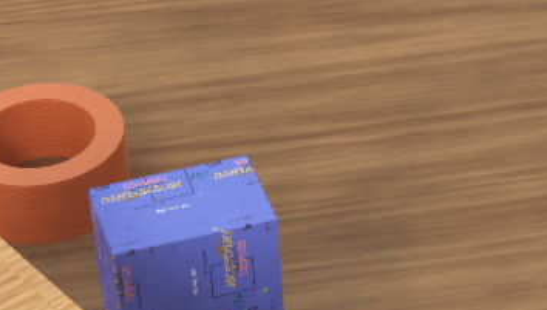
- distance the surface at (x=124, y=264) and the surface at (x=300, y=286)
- 0.236 m
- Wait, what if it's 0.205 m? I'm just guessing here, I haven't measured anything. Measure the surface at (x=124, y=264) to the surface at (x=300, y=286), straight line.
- 0.236 m
